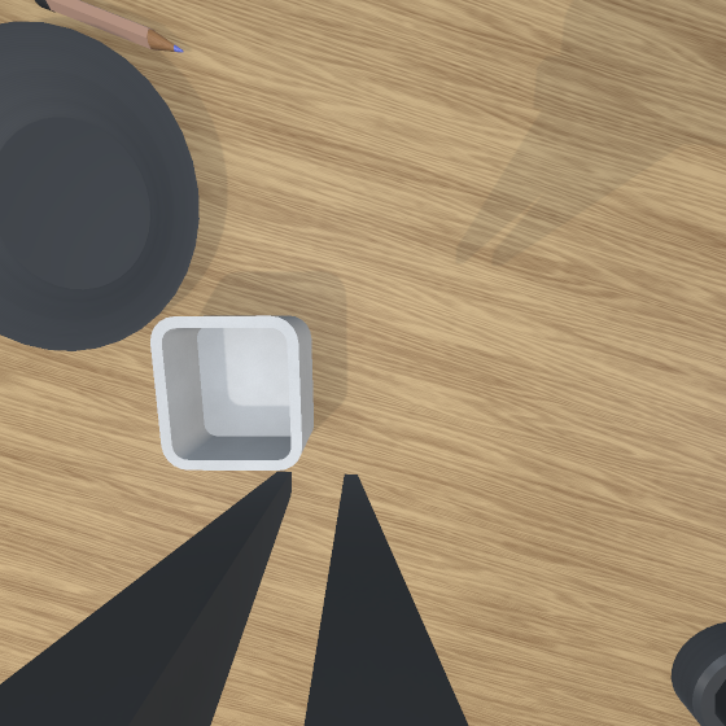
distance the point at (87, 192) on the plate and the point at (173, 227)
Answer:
About 6.4 centimetres apart.
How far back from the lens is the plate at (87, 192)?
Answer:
It's about 20.4 centimetres away.
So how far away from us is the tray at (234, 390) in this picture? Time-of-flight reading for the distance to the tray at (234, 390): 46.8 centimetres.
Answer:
46.8 centimetres from the camera.
